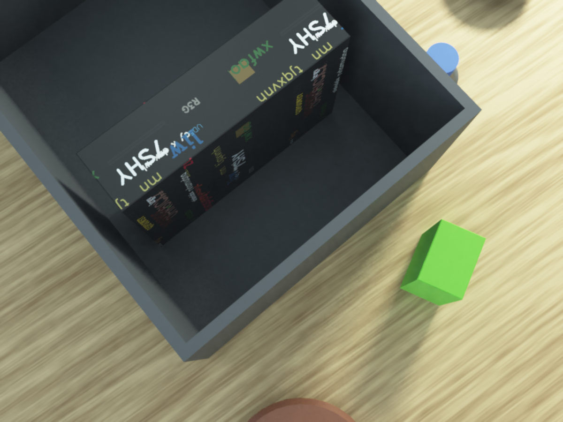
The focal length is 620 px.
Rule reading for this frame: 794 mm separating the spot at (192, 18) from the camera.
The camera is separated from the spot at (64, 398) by 696 mm.
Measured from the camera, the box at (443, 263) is 640 mm away.
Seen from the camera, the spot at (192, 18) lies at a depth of 794 mm.
